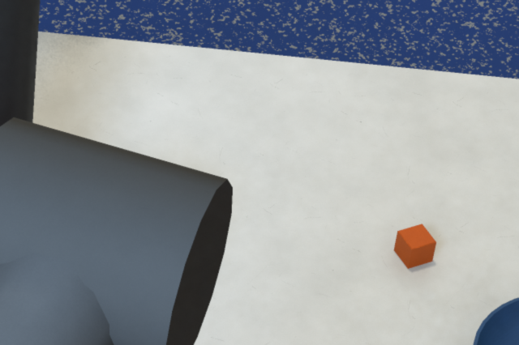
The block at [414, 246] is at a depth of 2.15 m.
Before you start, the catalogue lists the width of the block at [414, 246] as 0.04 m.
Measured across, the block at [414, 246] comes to 0.04 m.
